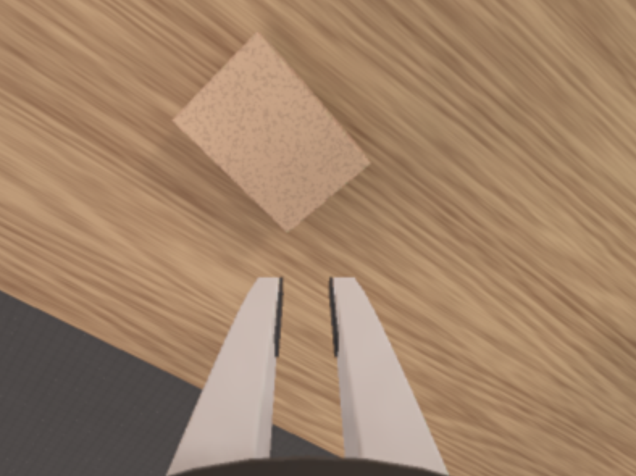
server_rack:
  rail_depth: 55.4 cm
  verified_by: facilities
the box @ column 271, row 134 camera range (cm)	14.7
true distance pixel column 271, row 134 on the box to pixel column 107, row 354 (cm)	121.9
